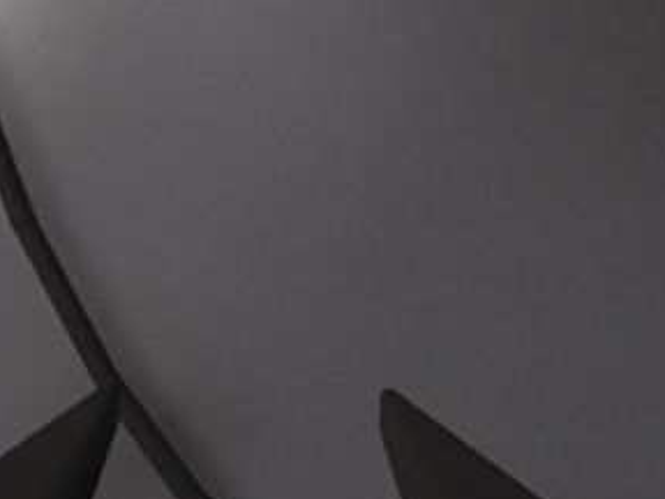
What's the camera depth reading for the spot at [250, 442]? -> ~26.9 cm
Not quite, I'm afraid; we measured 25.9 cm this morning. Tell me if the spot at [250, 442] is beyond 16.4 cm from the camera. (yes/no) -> yes
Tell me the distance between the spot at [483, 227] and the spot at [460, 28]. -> ~5.8 cm
